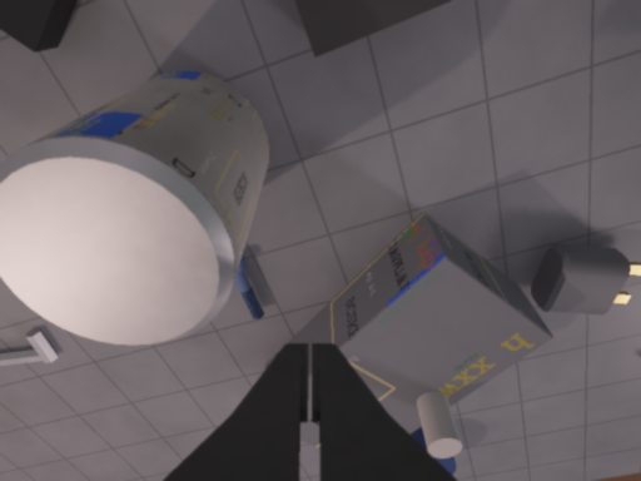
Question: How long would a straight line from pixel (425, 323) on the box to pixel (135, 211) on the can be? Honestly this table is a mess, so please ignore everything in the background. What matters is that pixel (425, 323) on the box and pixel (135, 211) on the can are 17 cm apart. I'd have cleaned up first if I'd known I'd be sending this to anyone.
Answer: 17 cm.

